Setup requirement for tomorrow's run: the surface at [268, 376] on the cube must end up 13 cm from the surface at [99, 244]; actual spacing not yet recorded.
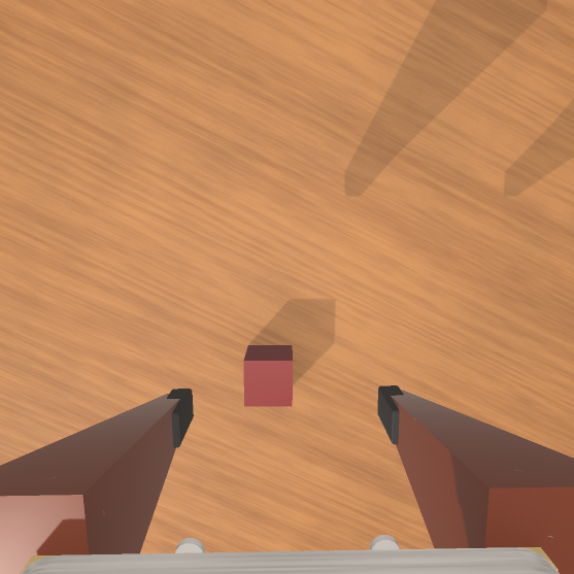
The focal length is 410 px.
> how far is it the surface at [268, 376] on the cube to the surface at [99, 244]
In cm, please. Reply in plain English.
~11.6 cm
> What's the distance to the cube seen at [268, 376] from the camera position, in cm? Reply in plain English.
Its depth is about 20.9 cm.
